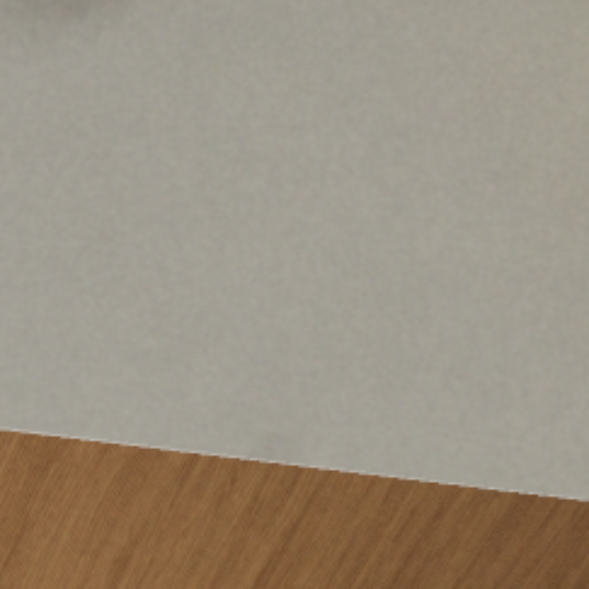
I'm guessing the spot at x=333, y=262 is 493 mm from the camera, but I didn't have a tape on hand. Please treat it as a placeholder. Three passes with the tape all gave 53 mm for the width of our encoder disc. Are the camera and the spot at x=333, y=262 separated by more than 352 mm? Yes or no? no
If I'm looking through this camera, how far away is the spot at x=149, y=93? 167 mm
